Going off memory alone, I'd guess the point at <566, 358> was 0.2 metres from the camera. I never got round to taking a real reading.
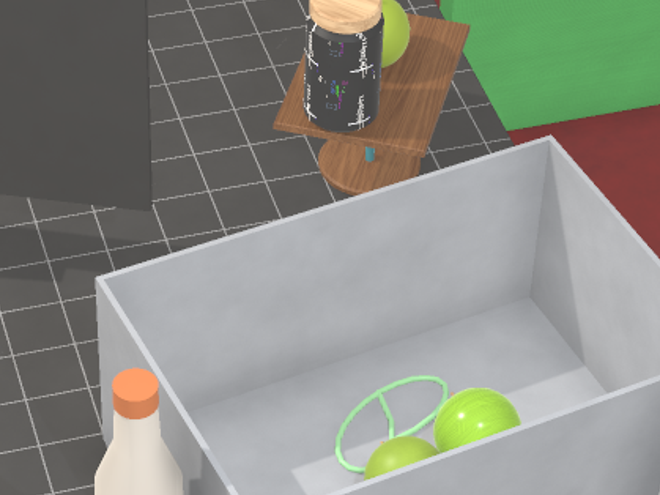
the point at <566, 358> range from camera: 1.9 metres
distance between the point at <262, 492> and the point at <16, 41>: 0.4 metres
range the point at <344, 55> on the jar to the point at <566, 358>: 0.3 metres
